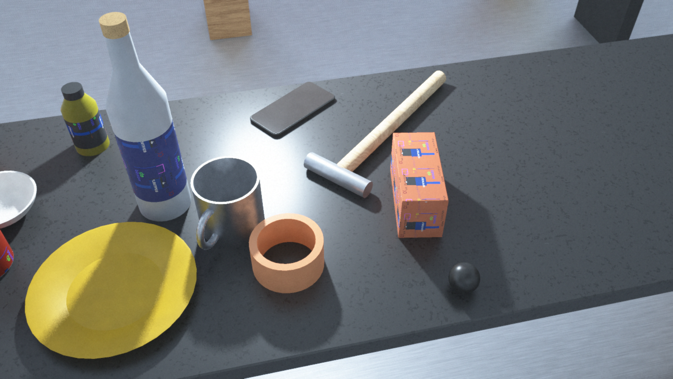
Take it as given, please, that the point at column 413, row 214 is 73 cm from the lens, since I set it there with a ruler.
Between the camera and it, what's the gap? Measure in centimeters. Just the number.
73
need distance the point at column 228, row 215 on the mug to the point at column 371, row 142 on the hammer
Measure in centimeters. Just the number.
24.4
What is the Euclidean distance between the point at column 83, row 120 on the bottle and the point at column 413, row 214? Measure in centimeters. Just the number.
45.4
